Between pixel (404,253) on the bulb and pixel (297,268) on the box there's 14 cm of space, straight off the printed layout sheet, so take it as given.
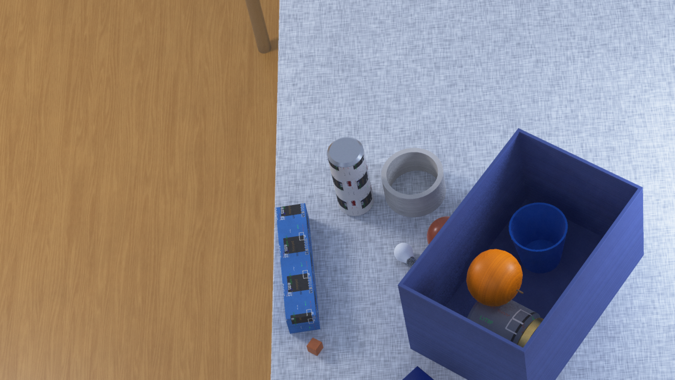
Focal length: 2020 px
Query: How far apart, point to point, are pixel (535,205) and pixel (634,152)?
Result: about 19 cm
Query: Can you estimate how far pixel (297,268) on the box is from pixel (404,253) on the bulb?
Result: 14 cm
